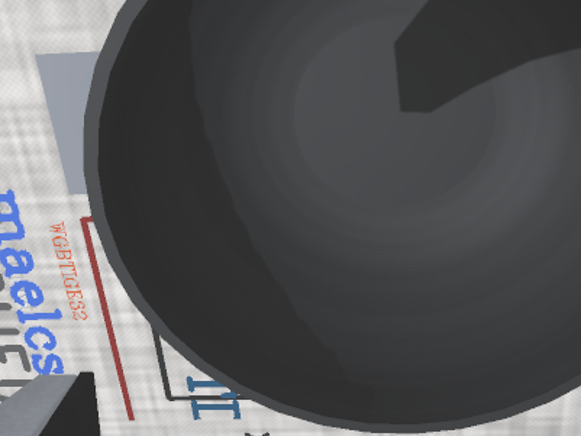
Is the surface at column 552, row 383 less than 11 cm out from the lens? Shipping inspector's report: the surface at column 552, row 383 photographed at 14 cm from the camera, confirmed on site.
No.

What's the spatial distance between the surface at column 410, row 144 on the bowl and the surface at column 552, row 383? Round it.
5 cm.

